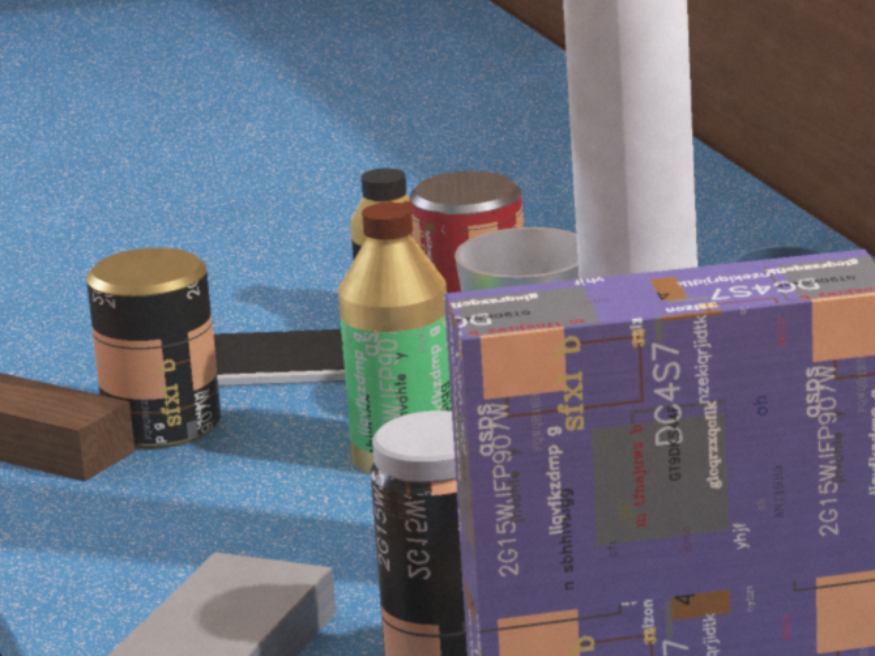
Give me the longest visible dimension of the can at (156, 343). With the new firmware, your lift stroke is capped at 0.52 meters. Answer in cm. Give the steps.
Distance: about 193.9 cm
Endpoints: (143, 249), (165, 447)
Span in pixels = sqrt((165 - 143)^2 + (447 - 249)^2) = 199 px
Focal length: about 3090 px
Real span = distance * span in pixels / focal length = 193.9 * 199 / 3090 = 12.5 cm
